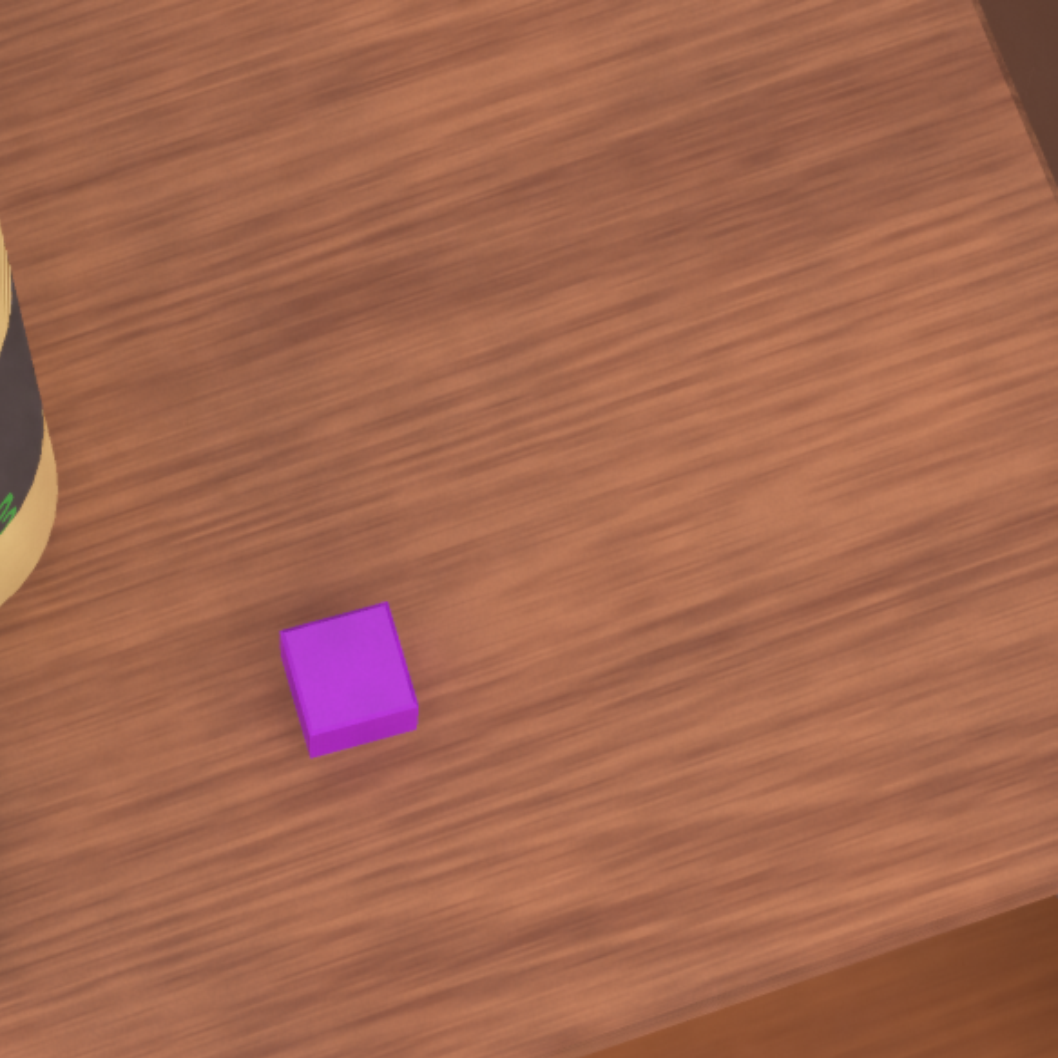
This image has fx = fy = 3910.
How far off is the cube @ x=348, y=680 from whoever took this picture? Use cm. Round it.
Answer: 72
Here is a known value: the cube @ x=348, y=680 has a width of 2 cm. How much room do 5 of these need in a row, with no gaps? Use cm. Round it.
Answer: 10
